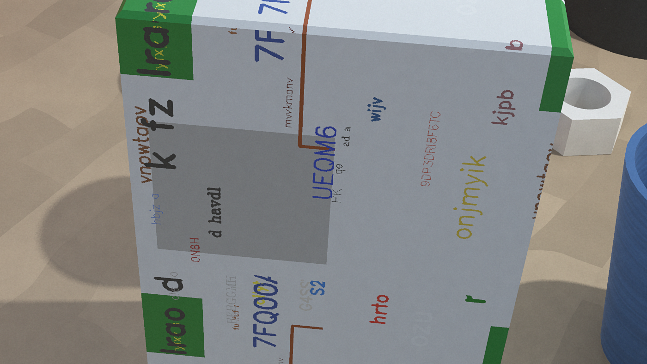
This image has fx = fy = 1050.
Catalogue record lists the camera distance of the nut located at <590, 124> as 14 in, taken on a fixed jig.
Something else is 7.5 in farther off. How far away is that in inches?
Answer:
21.5
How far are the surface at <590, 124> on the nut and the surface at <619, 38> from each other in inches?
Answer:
2.8
